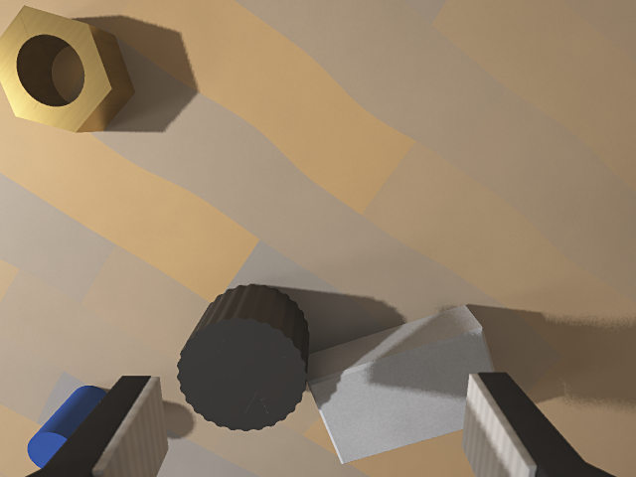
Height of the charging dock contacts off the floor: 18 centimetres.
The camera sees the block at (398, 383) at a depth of 14.9 centimetres.
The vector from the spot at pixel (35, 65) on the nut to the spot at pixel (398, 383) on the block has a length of 16.1 centimetres.
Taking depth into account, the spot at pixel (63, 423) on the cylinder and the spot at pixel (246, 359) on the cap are 7.7 centimetres apart.
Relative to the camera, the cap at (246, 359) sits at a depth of 13.8 centimetres.
